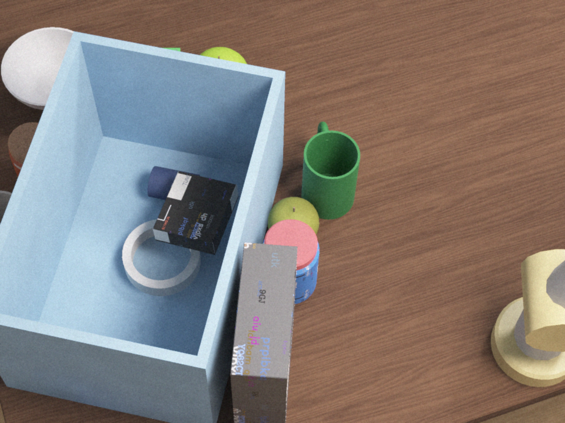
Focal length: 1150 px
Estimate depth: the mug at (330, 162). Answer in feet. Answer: 5
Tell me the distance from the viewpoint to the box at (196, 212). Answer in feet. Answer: 4.7
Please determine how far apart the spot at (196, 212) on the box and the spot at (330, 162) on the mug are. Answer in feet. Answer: 0.7
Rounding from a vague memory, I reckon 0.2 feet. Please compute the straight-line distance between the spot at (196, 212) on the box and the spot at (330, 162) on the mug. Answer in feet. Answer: 0.7
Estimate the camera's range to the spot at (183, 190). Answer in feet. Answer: 4.7
